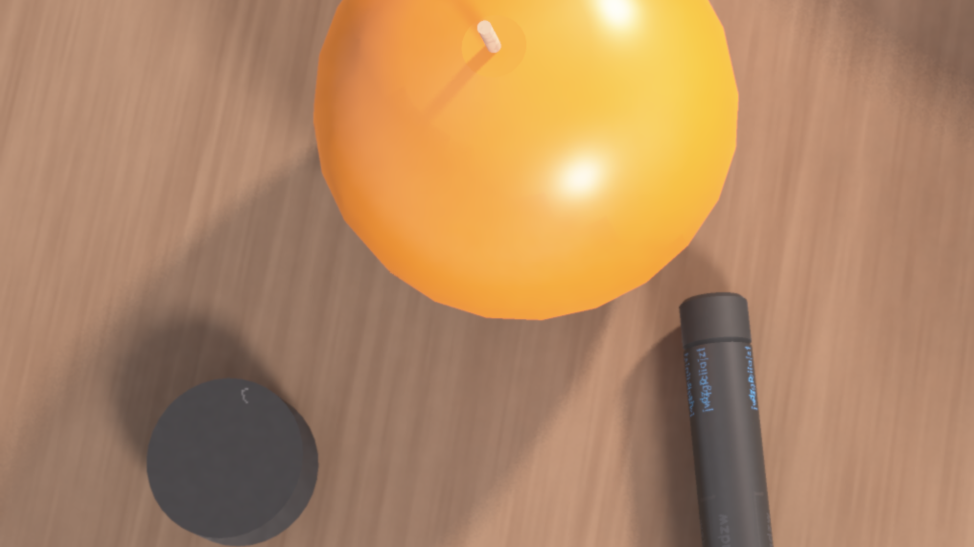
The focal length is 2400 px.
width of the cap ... 34 millimetres
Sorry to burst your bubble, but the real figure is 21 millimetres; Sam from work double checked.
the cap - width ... 21 millimetres
